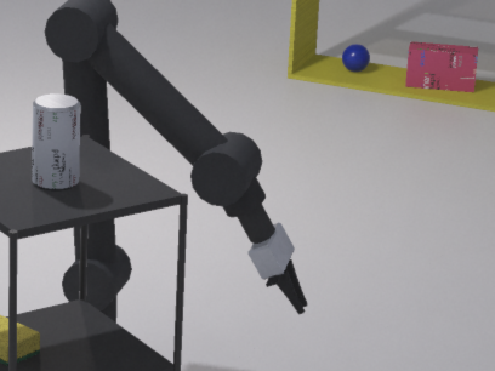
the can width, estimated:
0.2 ft
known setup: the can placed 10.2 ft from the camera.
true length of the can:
0.4 ft
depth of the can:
10.2 ft
